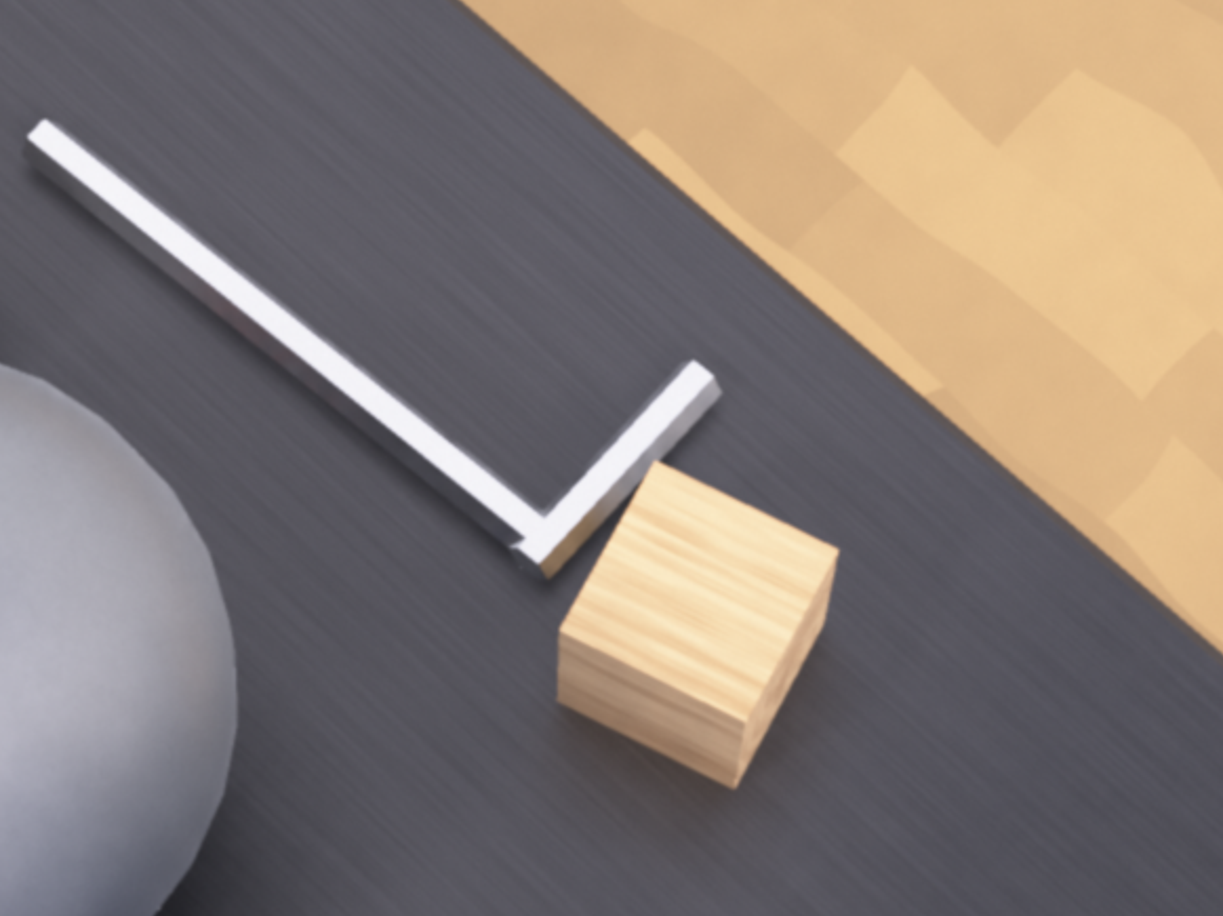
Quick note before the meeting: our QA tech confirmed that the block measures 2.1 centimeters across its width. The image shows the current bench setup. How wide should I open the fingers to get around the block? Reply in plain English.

Measured across, the block comes to 2.1 centimeters.

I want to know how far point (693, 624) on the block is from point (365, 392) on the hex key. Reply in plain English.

Going straight from point (693, 624) on the block to point (365, 392) on the hex key covers 4.3 centimeters.

